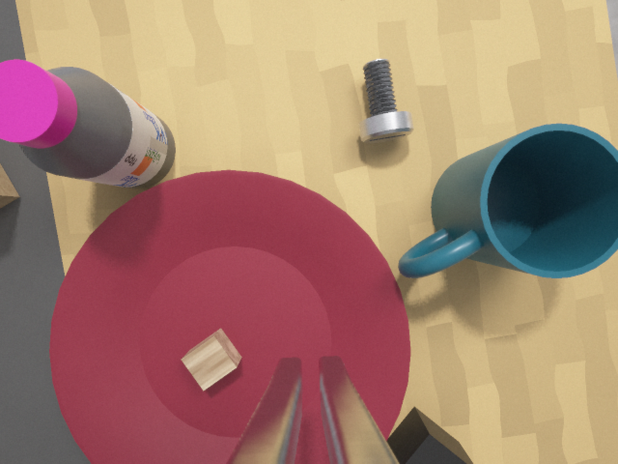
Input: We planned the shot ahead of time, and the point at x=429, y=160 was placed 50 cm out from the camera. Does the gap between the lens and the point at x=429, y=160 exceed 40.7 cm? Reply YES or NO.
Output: YES
